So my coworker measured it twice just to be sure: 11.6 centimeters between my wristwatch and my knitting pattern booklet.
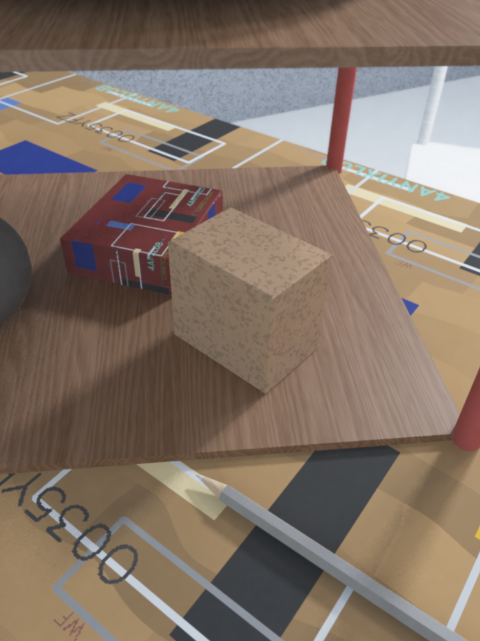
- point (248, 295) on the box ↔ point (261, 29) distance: 11.7 centimeters.
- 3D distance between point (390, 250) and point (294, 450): 18.6 centimeters.
